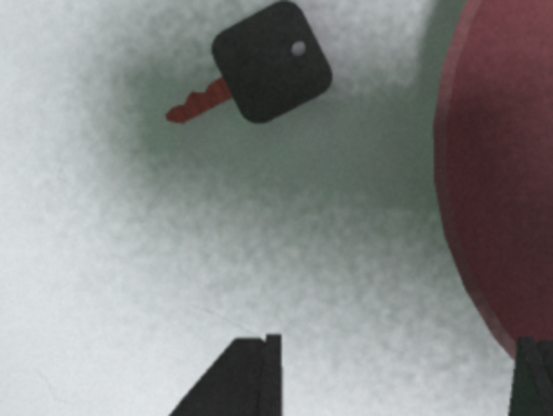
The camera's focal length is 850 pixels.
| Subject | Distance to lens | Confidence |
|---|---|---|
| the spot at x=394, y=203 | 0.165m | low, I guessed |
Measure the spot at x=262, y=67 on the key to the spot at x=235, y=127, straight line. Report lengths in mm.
18 mm
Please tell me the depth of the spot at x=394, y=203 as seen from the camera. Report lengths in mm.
225 mm
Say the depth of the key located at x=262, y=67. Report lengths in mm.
226 mm
